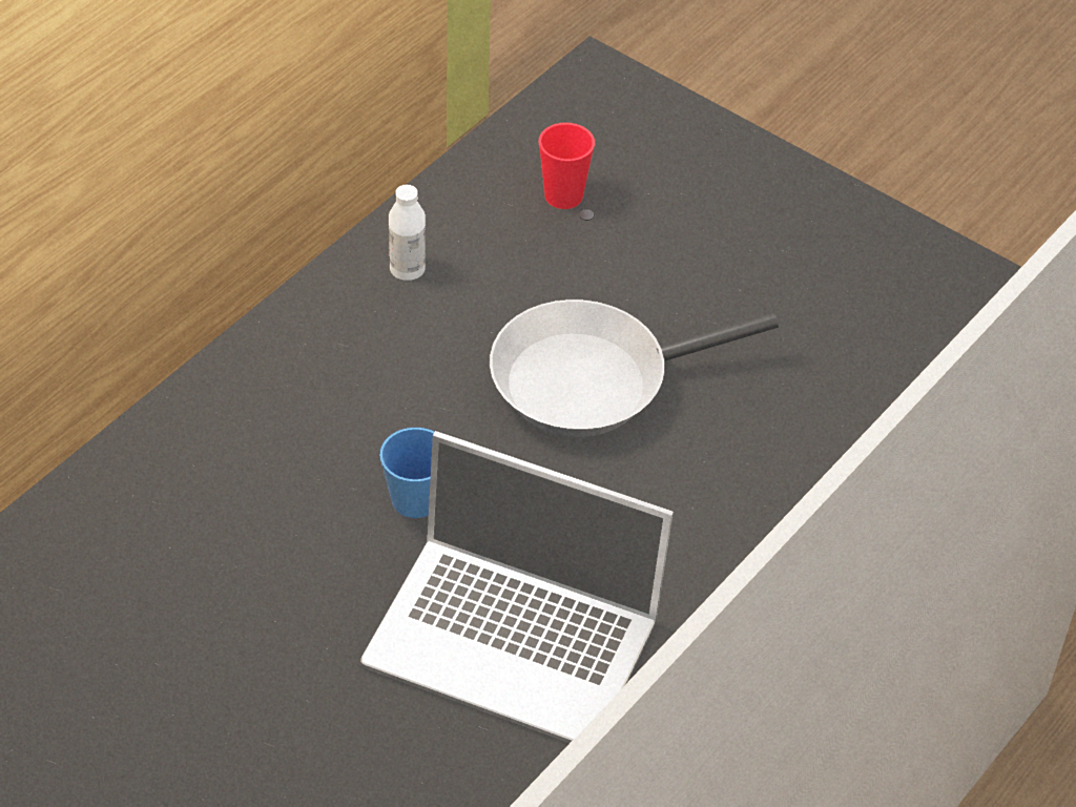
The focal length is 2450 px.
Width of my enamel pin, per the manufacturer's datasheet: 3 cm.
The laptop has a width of 32 cm.
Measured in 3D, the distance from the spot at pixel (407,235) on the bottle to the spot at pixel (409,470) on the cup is 38 cm.
